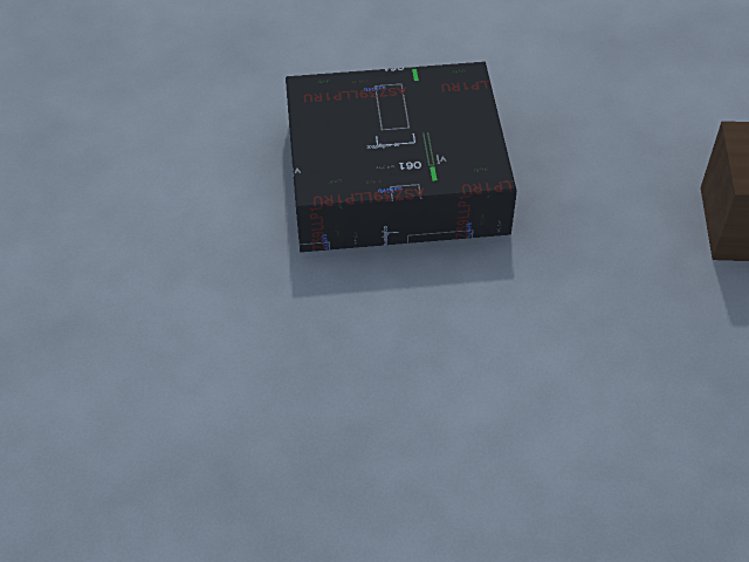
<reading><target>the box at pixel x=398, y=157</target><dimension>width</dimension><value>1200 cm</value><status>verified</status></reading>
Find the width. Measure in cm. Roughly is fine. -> 1200 cm can't be right. It looks like about 8 cm.
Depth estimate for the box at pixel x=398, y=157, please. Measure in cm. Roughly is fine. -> About 45 cm.
